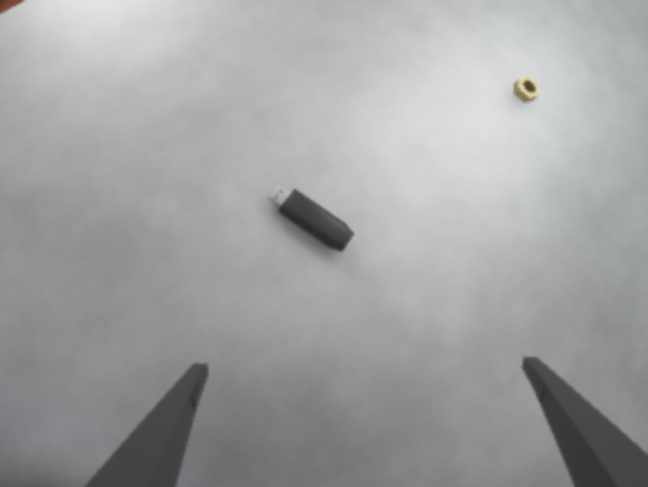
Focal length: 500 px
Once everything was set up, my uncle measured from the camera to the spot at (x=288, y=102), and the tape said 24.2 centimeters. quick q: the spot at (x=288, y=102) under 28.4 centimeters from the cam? Yes.
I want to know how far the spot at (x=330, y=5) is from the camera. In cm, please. The depth is 26.1 centimeters.
